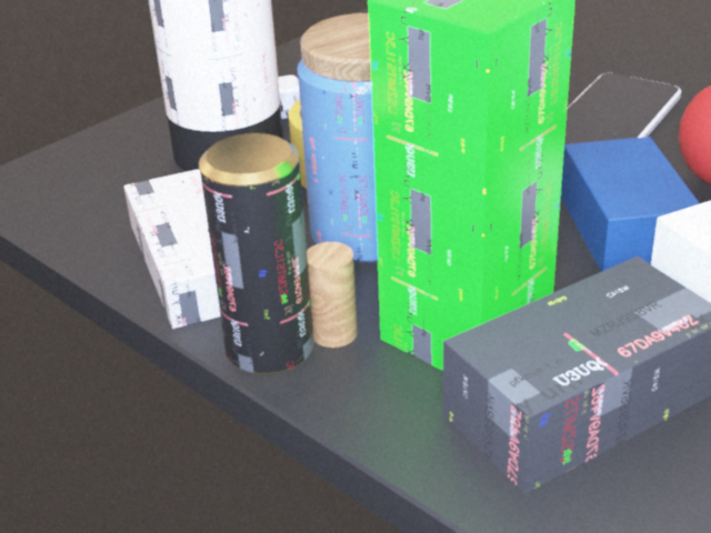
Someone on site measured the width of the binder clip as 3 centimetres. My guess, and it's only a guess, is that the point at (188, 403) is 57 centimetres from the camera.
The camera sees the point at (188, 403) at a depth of 203 centimetres.
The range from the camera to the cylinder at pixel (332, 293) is 62 centimetres.
